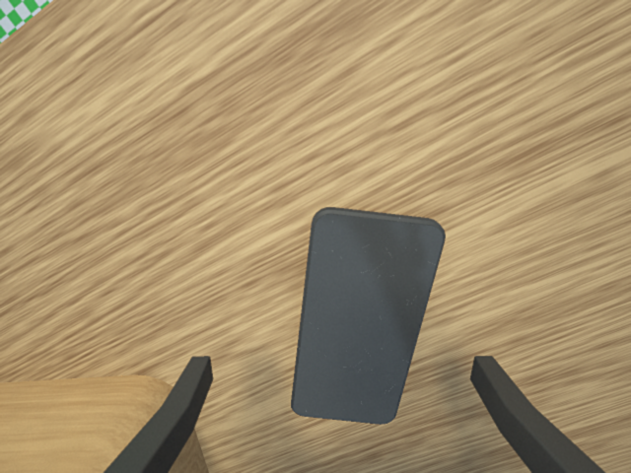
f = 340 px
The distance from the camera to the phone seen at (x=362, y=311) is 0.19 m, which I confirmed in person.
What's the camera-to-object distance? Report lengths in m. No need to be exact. 0.19
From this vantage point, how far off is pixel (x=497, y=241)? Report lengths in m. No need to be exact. 0.18
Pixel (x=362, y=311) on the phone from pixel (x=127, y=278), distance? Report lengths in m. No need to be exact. 0.13
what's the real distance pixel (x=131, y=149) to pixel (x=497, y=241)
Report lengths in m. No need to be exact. 0.19
